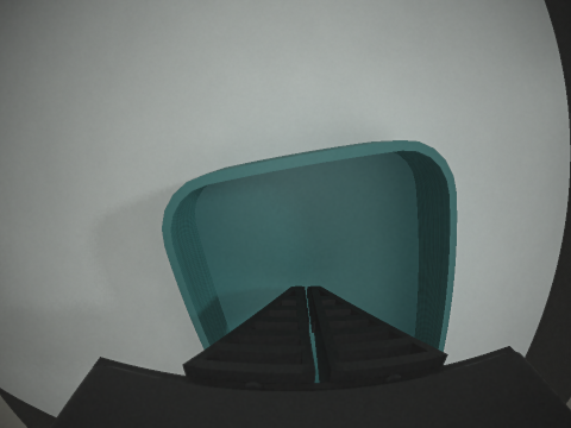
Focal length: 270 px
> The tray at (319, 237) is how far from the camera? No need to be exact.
Around 5 in
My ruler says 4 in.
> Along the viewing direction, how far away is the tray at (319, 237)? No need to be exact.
4 in
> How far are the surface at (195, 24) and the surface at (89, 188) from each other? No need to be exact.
Around 3 in
